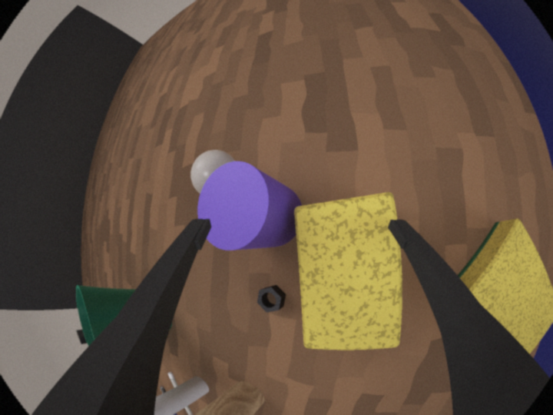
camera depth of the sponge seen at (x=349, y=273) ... 4 in.
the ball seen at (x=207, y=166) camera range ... 6 in.
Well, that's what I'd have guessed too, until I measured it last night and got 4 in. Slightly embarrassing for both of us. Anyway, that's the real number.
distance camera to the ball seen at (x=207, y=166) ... 4 in.
